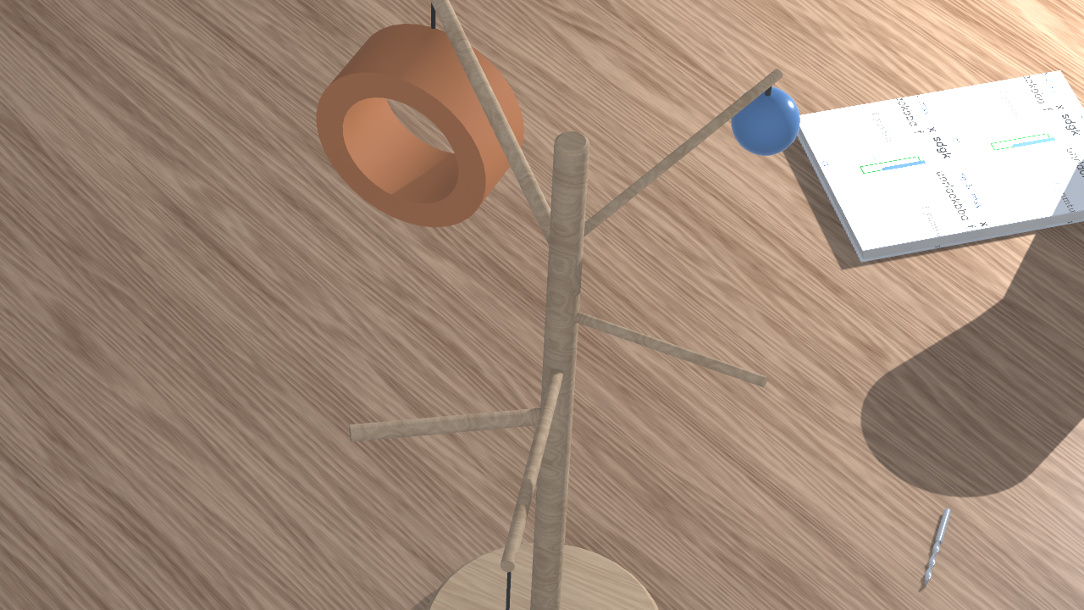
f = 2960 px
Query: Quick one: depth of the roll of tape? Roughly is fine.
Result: 175 centimetres, roughly.
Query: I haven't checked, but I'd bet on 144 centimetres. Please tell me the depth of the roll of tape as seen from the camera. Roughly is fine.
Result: About 175 centimetres from the camera.
